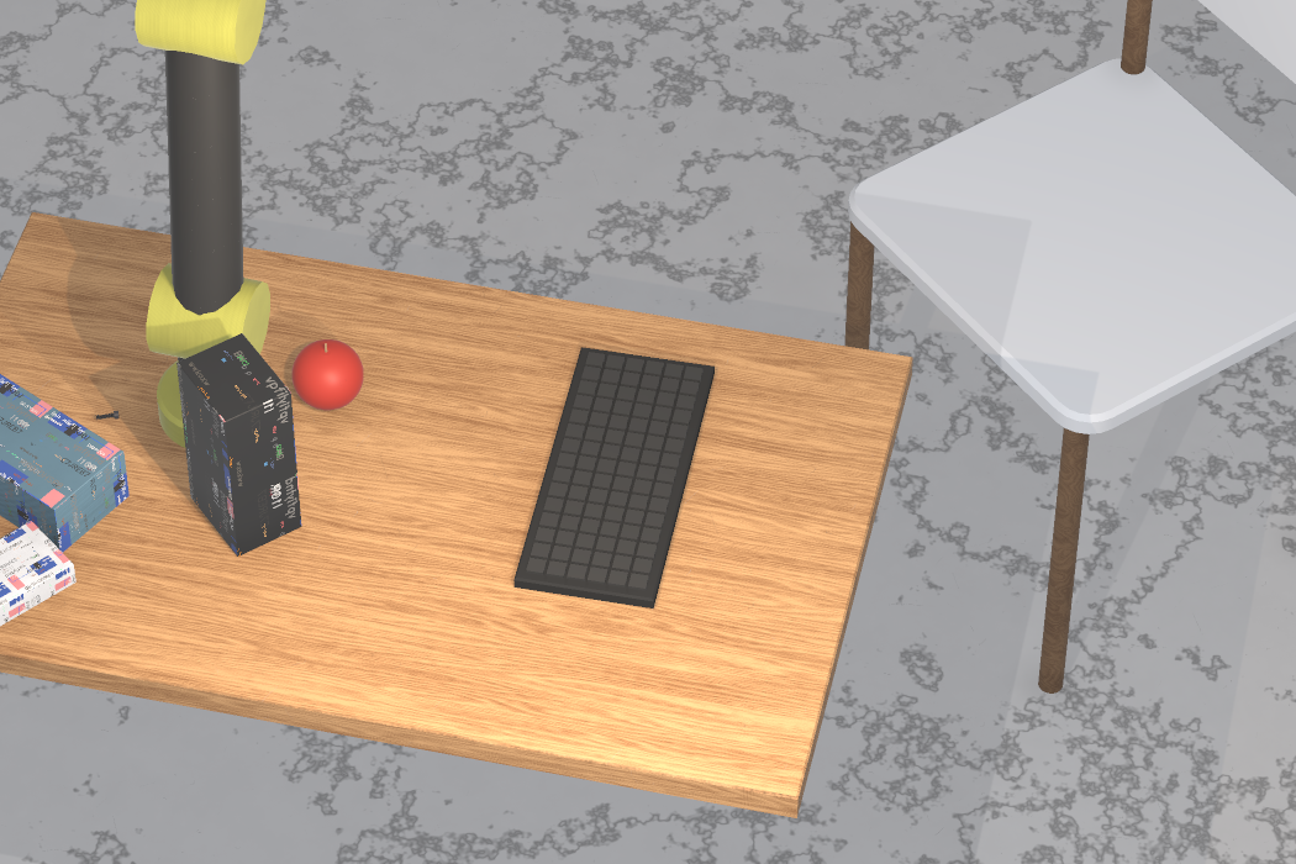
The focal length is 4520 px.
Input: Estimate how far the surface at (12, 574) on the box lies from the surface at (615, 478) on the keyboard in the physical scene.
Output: Estimated: 0.56 m.
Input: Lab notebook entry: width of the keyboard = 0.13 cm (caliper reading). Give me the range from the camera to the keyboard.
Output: Depth: 4.2 m.
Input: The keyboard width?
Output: 0.13 cm can't be right. It looks like about 0.13 m.
